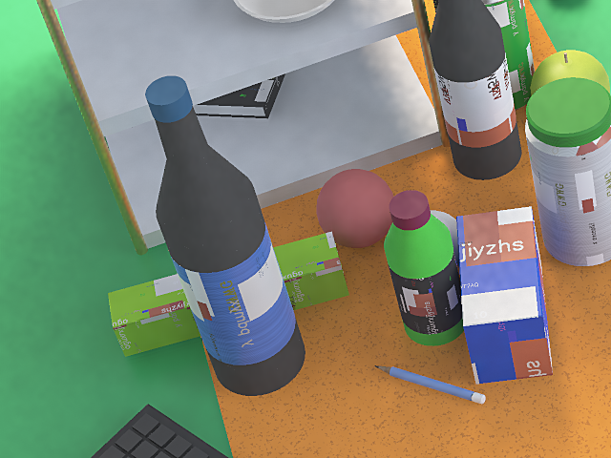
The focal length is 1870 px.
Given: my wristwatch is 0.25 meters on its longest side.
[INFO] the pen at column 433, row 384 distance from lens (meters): 1.46
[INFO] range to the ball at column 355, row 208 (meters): 1.53
